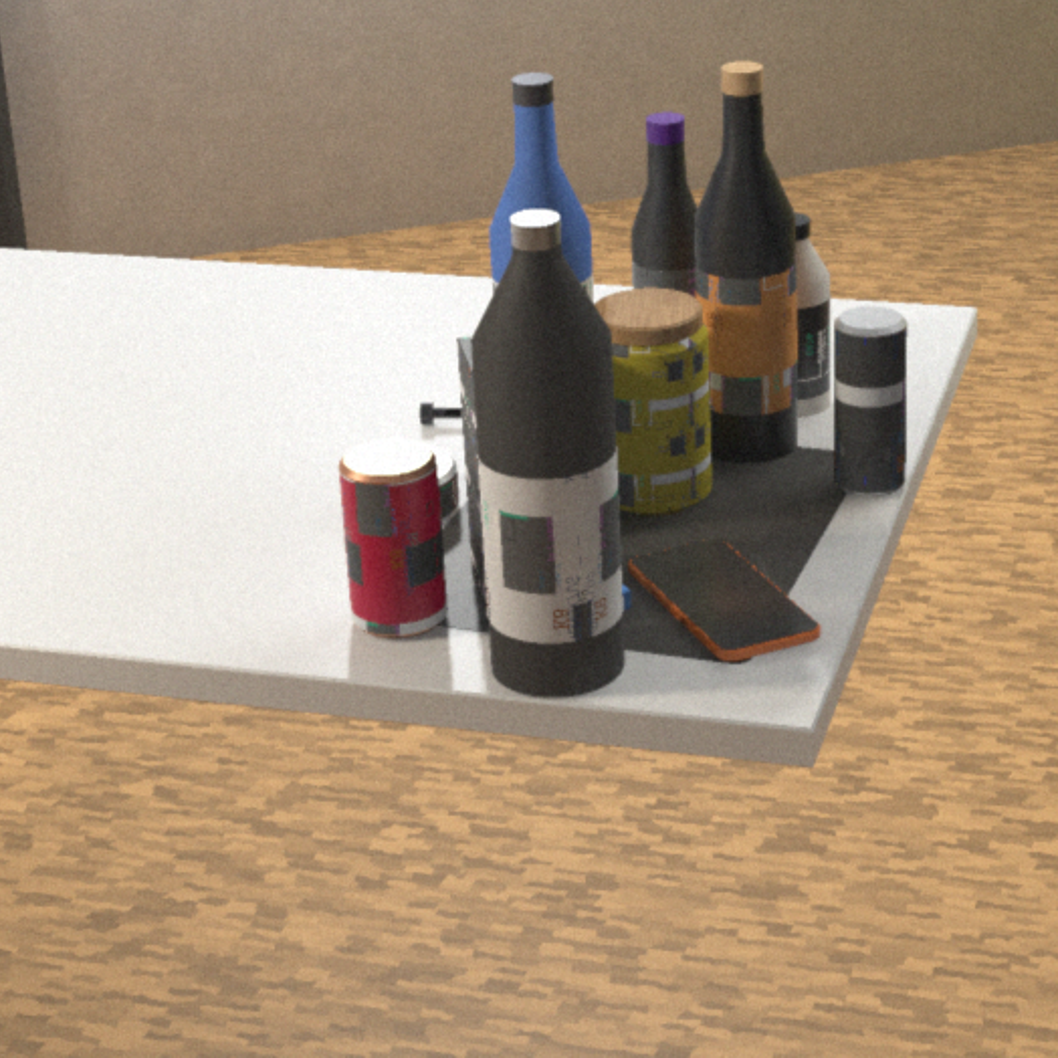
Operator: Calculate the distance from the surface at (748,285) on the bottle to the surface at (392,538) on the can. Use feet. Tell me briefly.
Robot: roughly 1.2 feet
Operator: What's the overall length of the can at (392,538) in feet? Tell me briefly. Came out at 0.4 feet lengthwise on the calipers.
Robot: 0.4 feet.
